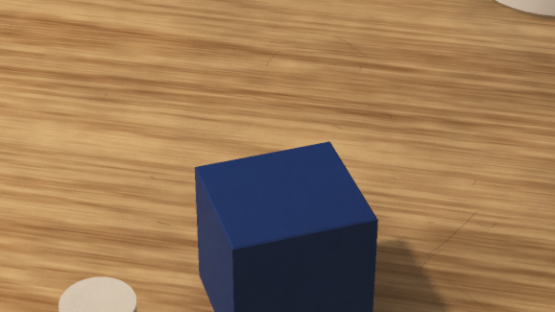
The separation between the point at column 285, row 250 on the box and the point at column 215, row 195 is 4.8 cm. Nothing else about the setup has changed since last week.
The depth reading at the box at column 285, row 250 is 64.5 cm.
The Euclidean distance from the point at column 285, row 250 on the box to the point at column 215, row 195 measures 4.8 cm.
